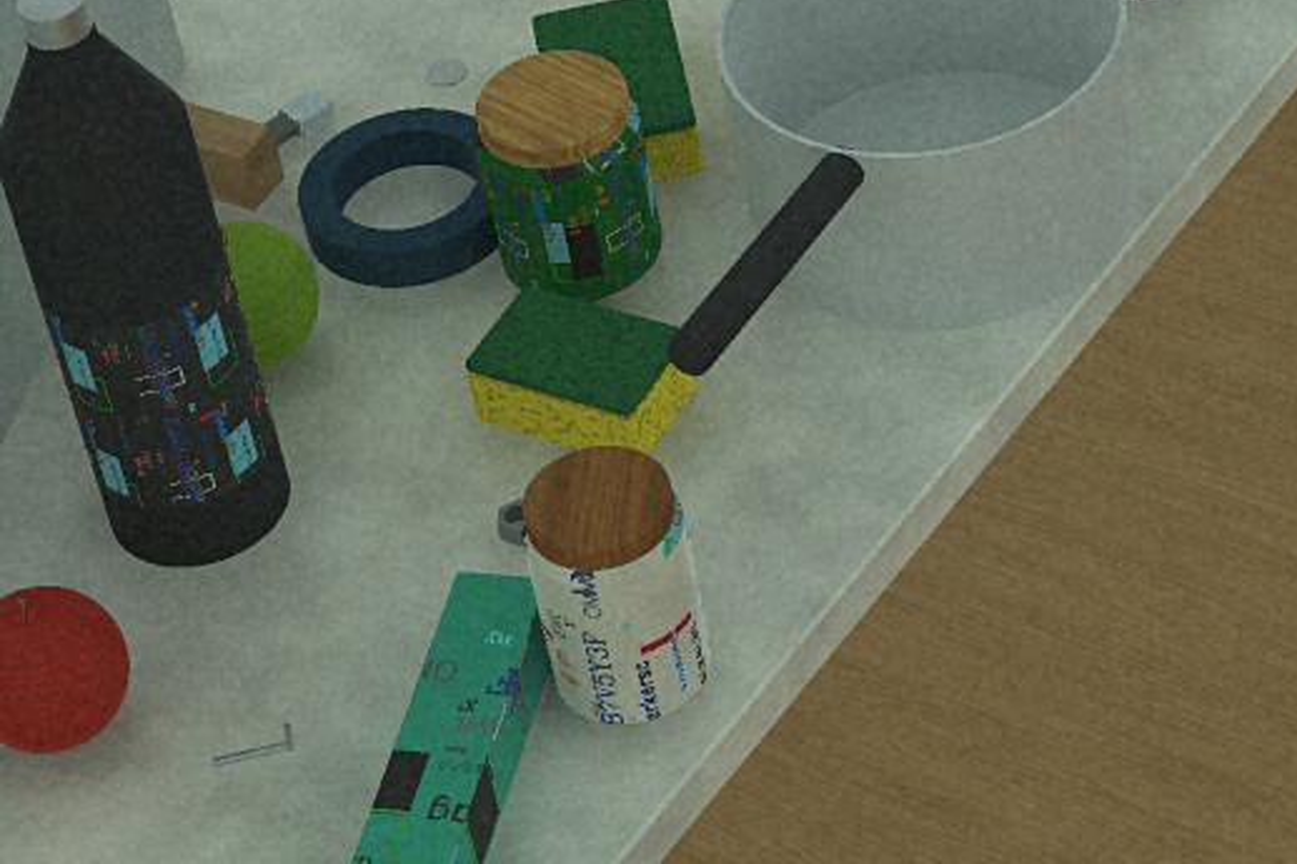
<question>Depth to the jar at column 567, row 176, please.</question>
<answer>approx. 2.22 m</answer>
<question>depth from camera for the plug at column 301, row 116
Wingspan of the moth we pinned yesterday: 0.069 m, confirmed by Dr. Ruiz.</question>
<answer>approx. 2.4 m</answer>
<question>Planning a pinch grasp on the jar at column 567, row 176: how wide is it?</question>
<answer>approx. 0.08 m</answer>
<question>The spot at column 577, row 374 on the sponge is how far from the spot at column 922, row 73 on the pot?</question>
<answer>approx. 0.29 m</answer>
